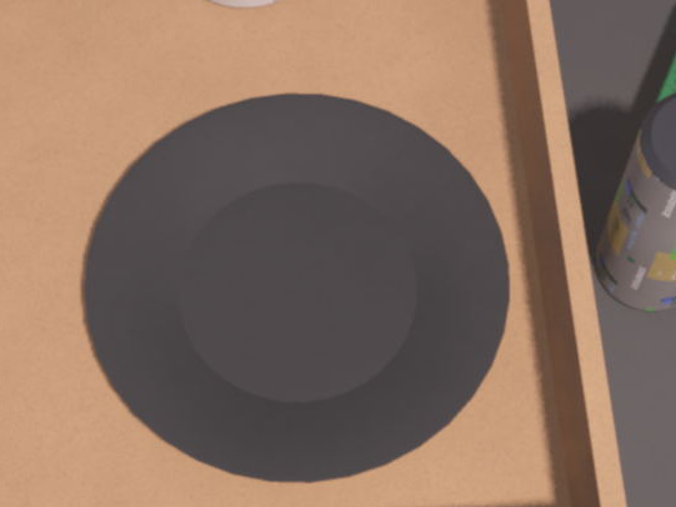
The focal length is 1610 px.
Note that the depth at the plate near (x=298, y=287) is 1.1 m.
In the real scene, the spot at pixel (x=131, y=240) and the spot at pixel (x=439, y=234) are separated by 0.21 m, point to point.
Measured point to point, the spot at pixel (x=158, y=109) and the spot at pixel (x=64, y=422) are 0.24 m apart.
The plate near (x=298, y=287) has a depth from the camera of 1.1 m.
